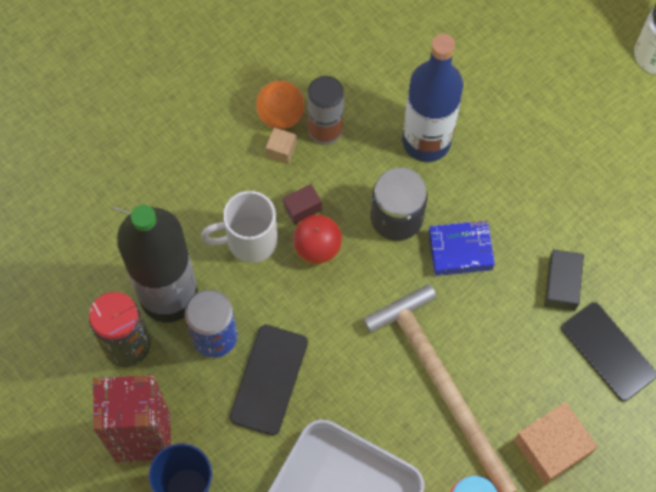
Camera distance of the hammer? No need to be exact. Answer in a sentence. Measured from the camera, the hammer is 194 cm away.
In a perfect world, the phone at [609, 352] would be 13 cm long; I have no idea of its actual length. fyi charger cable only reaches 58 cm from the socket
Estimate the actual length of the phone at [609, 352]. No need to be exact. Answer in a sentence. Along its longest axis, the phone at [609, 352] measures 14 cm.
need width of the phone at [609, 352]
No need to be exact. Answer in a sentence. The physical width of the phone at [609, 352] comes out to 7 cm.
